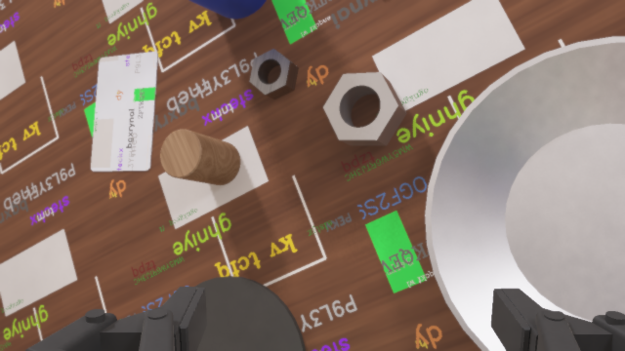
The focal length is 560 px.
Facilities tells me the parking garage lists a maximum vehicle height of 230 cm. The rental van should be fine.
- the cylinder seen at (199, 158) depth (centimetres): 32.3
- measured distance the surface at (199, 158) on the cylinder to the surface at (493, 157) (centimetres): 16.2
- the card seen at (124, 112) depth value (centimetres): 40.6
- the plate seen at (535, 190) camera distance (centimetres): 29
